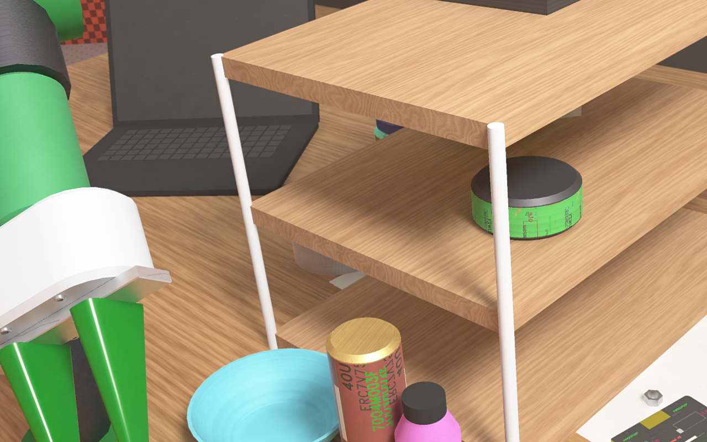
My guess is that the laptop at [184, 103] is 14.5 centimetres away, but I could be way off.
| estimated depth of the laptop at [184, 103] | 140.3 centimetres |
